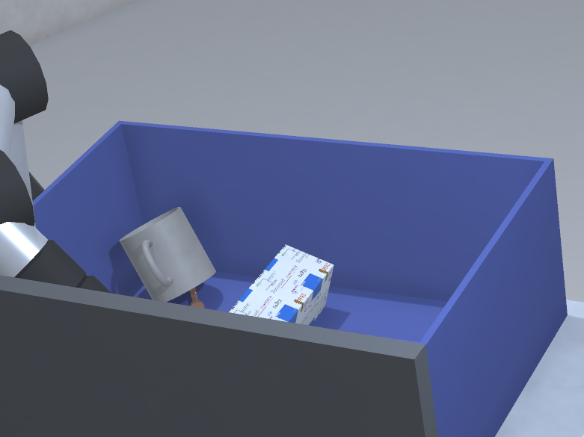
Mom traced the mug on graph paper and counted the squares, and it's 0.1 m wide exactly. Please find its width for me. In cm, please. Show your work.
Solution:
Physical size = 10.0 cm (your figure)
So the width is 10.0 cm.
